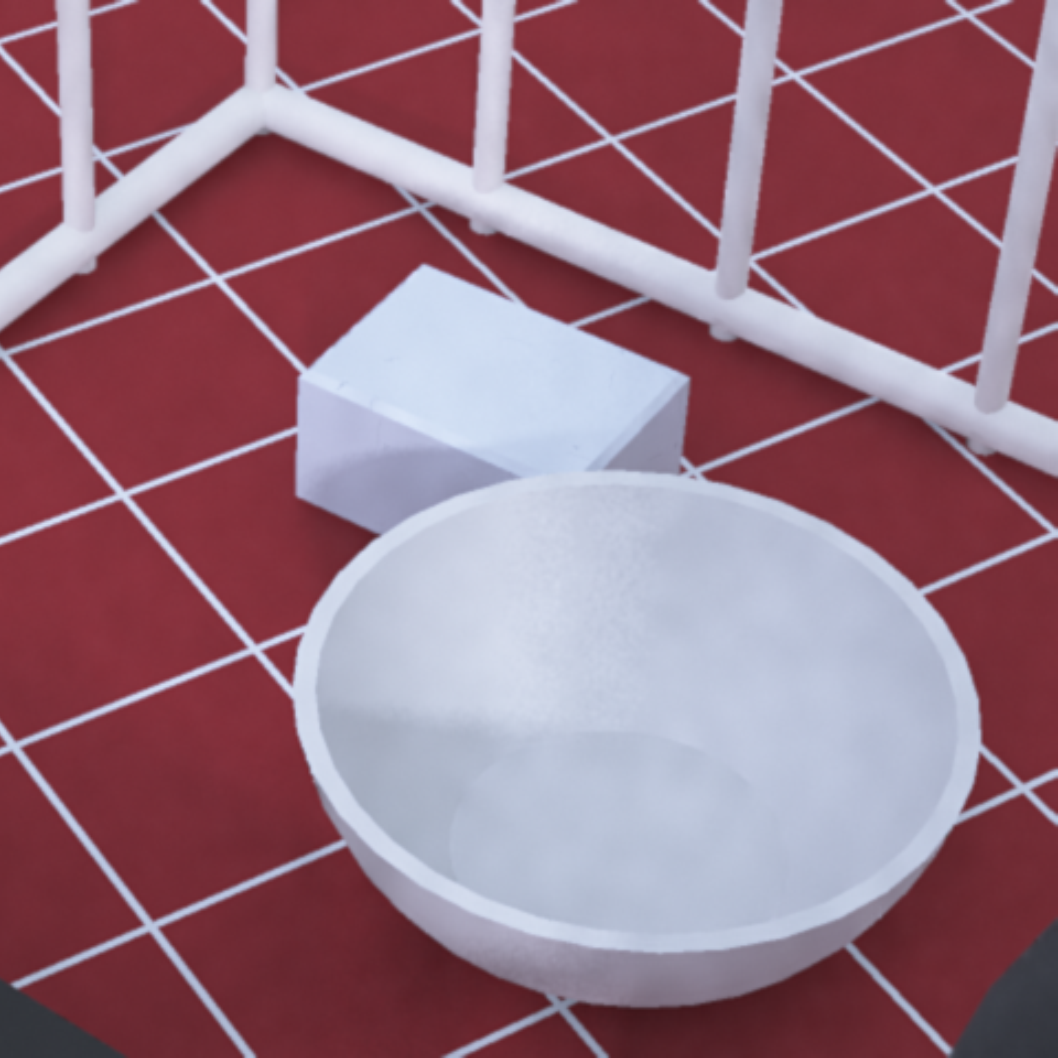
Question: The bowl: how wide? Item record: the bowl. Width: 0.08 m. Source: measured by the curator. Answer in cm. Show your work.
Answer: Physical size ≈ 8.0 cm (from the question)
Answer: 8.0 cm
